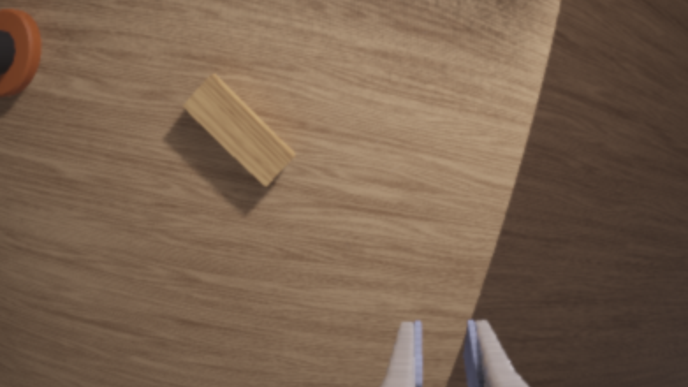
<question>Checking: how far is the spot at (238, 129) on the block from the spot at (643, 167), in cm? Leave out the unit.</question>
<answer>173.6</answer>
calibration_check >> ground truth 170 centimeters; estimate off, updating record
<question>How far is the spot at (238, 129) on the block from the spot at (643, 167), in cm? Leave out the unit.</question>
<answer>170</answer>
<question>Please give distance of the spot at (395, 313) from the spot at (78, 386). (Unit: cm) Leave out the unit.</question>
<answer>42.9</answer>
